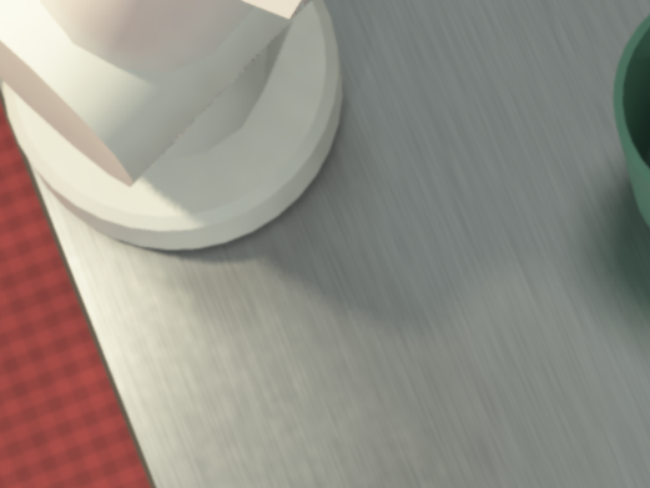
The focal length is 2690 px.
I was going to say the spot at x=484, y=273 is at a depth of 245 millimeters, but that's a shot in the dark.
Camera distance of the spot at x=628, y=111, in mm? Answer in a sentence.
The range from the camera to the spot at x=628, y=111 is 870 millimeters.
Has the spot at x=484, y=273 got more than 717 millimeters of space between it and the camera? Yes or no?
Yes
